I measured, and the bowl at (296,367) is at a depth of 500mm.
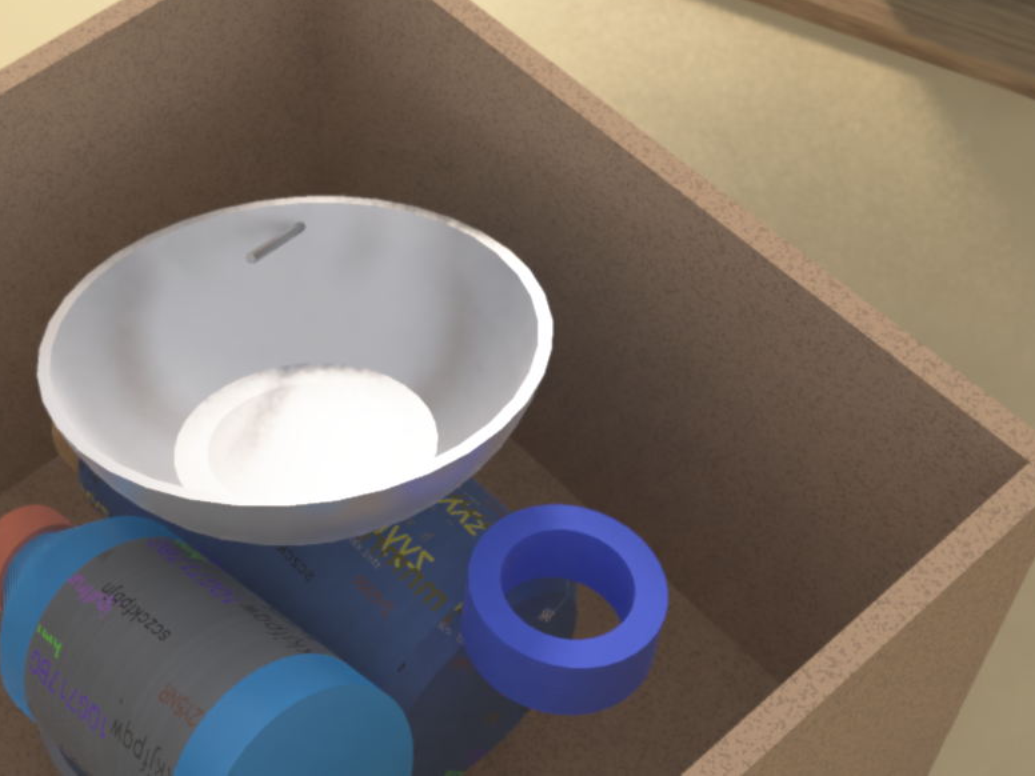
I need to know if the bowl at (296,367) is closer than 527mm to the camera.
yes
